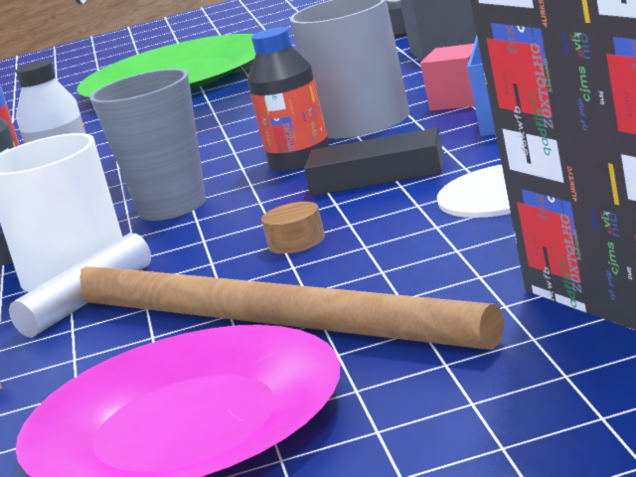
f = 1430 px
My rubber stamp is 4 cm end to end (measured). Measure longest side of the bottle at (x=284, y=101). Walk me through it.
Depth: about 114.3 cm
Edges: (268, 30), (302, 167)
Size in the image = sqrt((302 - 268)^2 + (167 - 30)^2) = 141 px
Physical size = depth * size in the image / focal length = 114.3 * 141 / 1430 = 11.3 cm
